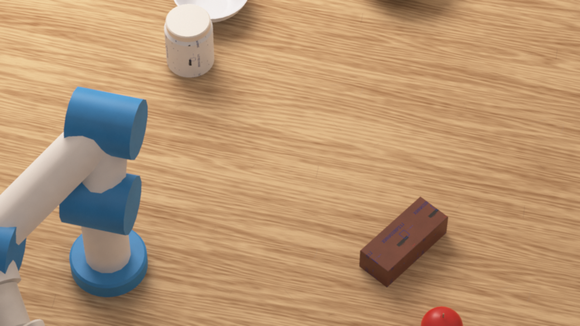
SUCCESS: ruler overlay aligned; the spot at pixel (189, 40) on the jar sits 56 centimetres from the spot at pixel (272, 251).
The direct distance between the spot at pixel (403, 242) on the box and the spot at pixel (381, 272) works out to 9 centimetres.
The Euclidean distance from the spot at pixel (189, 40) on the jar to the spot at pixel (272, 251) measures 56 centimetres.
